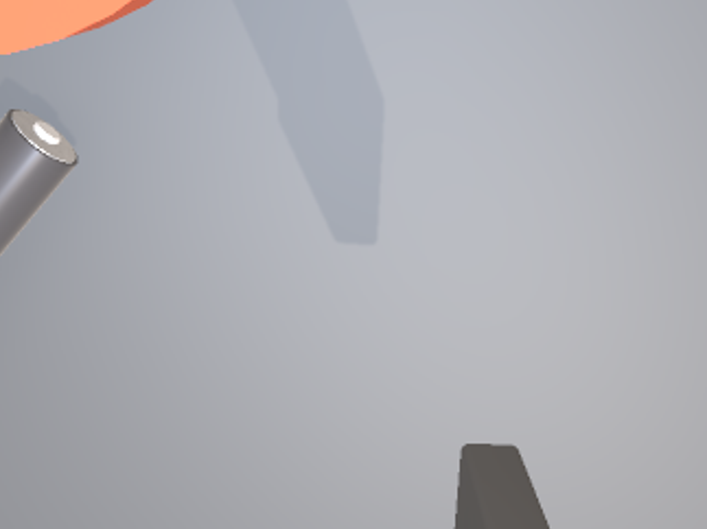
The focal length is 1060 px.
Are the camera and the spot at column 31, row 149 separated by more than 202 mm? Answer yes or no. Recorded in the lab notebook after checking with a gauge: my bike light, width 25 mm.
No
